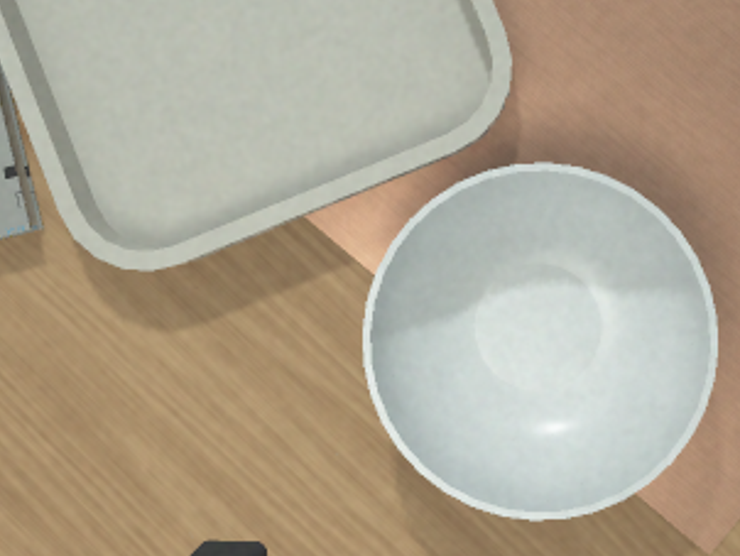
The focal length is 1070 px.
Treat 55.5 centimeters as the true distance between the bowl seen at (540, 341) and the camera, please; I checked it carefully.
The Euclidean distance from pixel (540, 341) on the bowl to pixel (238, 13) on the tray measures 23.3 centimeters.
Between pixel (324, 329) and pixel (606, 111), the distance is 18.7 centimeters.
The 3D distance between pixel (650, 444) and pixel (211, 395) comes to 22.9 centimeters.
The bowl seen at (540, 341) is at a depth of 55.5 centimeters.
